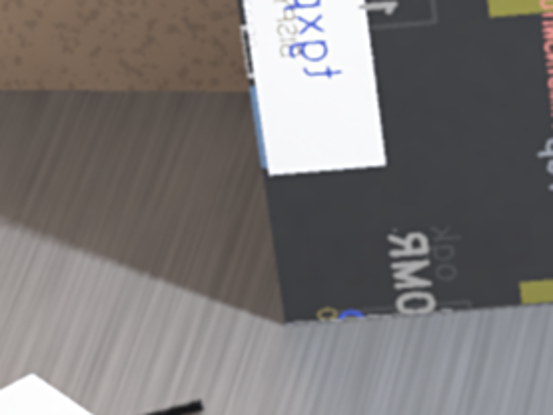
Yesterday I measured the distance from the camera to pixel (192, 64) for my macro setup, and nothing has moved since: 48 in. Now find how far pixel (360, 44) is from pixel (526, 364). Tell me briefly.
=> It comes to 3.5 in.
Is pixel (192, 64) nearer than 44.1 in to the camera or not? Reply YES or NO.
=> NO
